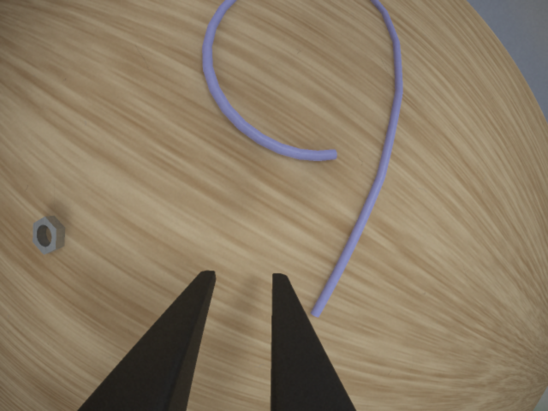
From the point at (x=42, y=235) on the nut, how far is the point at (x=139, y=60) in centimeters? The direct distance between the point at (x=42, y=235) on the nut and the point at (x=139, y=60) works out to 10 centimeters.
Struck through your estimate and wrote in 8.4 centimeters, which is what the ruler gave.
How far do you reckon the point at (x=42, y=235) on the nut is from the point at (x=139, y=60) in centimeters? The point at (x=42, y=235) on the nut and the point at (x=139, y=60) are 8.4 centimeters apart.
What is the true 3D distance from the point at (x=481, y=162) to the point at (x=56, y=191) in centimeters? Taking depth into account, the point at (x=481, y=162) and the point at (x=56, y=191) are 23.3 centimeters apart.
